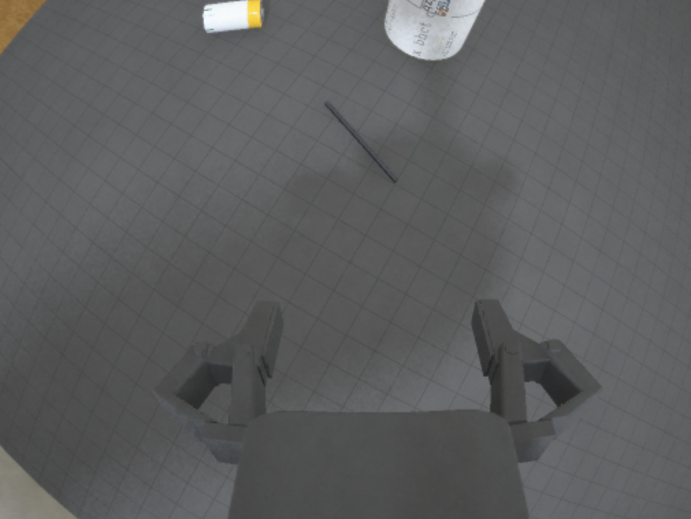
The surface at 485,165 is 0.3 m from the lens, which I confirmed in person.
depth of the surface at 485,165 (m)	0.3
